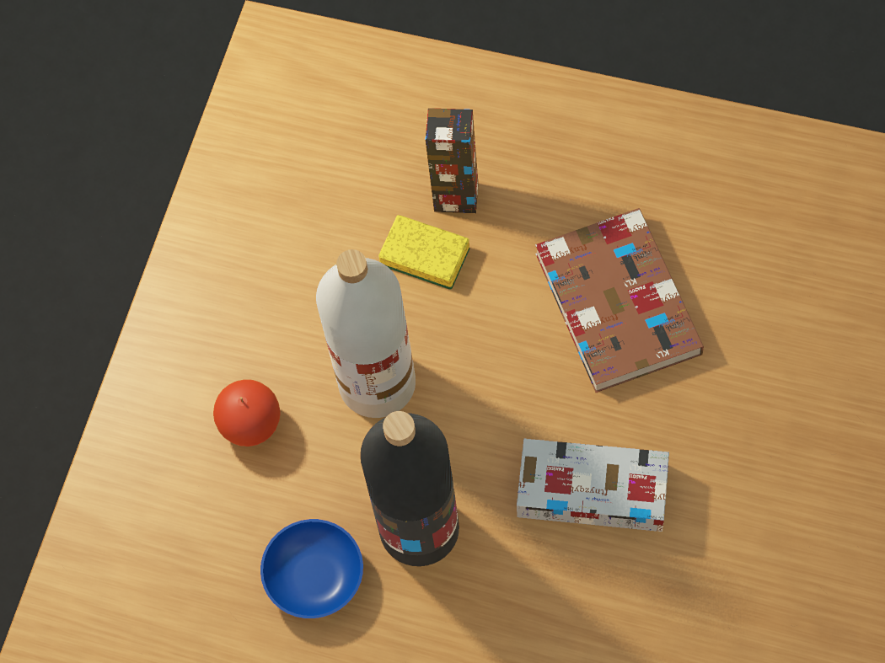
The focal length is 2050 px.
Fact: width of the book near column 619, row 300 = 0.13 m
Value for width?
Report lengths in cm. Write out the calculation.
Actual span = 13.0 cm (your figure)
Answer: 13.0 cm
